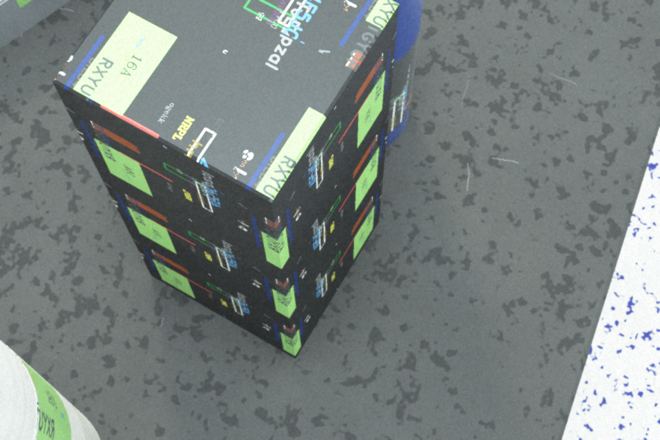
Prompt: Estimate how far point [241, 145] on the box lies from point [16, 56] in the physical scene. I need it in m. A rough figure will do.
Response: 0.25 meters

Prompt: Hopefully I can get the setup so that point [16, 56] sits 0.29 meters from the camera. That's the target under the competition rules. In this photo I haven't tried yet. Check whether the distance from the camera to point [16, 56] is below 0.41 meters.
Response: Nope

